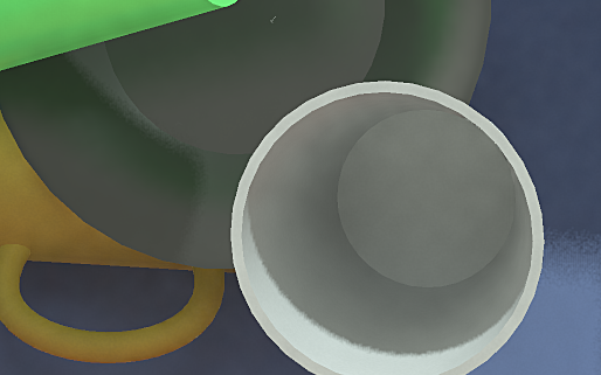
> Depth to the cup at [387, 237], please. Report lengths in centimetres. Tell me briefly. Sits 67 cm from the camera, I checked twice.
67 cm from the camera.
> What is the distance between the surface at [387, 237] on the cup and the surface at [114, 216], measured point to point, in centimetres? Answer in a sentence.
It comes to 7.7 cm.
